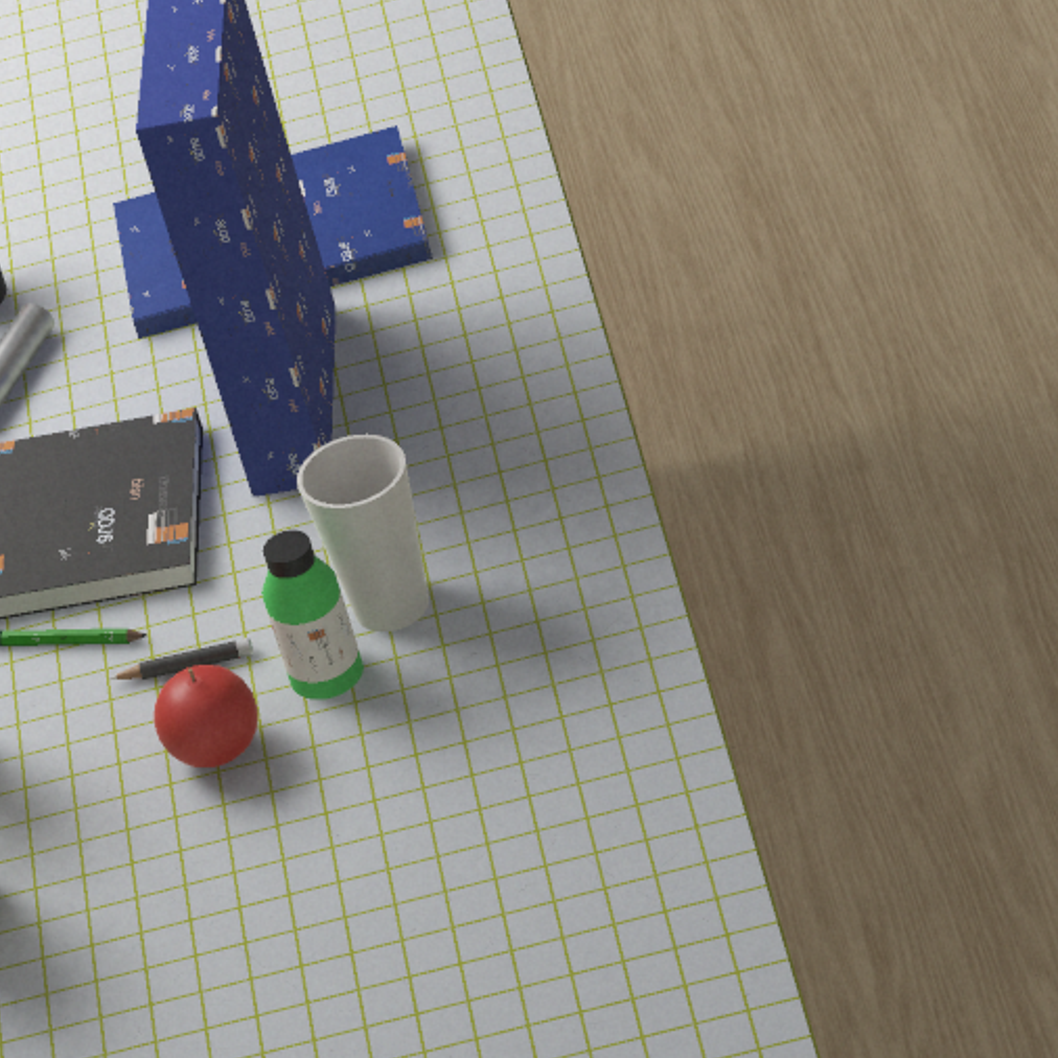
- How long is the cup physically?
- 0.12 meters
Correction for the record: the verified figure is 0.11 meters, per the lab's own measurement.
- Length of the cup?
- 0.11 meters
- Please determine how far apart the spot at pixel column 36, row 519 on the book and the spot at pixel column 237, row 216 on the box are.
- 0.25 meters
